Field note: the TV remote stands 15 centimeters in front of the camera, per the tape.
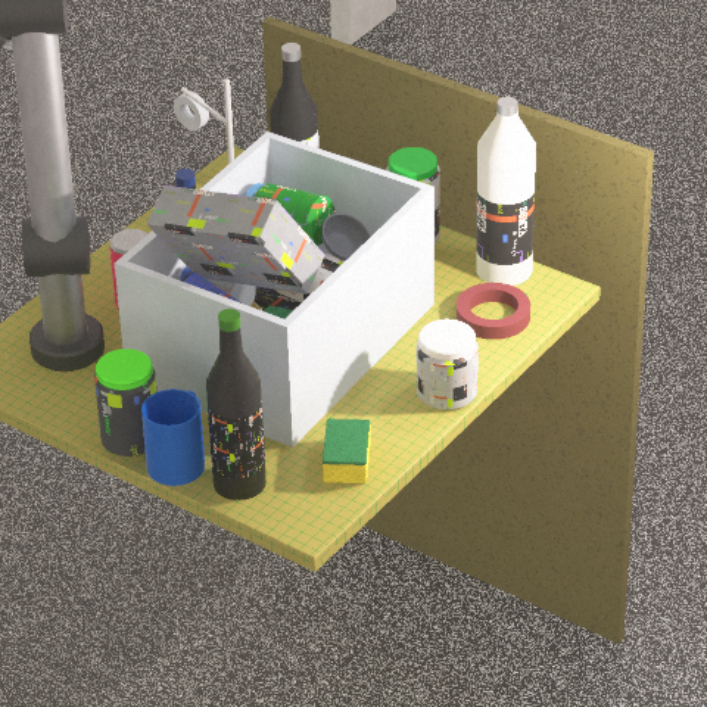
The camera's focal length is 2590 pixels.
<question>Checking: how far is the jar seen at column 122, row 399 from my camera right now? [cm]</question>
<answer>About 368 cm from the camera.</answer>
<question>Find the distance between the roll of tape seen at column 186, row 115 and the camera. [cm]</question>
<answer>Its depth is about 415 cm.</answer>
